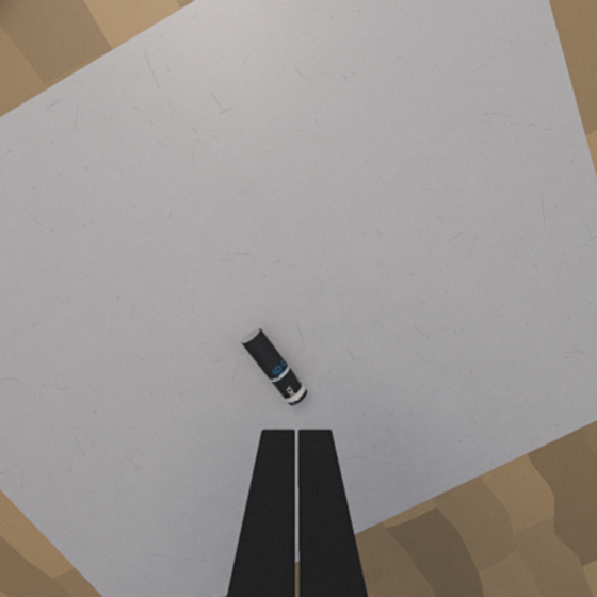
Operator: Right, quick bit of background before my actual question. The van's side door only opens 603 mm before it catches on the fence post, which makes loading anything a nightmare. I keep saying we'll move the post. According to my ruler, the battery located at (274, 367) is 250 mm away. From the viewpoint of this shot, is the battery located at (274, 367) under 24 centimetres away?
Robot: no
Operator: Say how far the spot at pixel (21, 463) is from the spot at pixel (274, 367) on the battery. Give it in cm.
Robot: 20.5 centimetres
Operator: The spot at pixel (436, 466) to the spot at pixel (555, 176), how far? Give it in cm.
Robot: 23 centimetres
